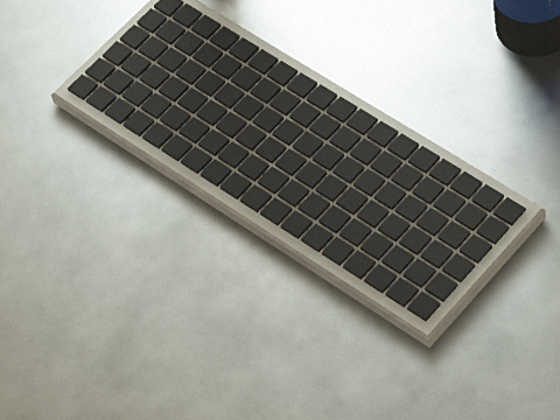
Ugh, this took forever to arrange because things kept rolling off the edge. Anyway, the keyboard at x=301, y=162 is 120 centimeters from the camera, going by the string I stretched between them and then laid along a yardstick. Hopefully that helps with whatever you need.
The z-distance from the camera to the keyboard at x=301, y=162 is 120 centimeters.
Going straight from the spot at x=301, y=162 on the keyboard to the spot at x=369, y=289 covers 9 centimeters.
